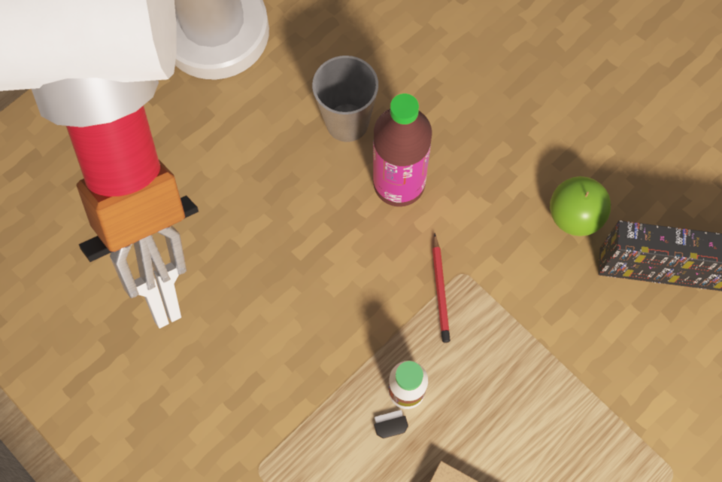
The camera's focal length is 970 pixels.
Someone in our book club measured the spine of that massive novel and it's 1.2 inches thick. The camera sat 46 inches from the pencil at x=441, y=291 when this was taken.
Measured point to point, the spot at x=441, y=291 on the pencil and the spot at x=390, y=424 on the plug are 7 inches apart.
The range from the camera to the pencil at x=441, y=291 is 46 inches.
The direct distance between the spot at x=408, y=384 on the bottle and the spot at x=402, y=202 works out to 10 inches.
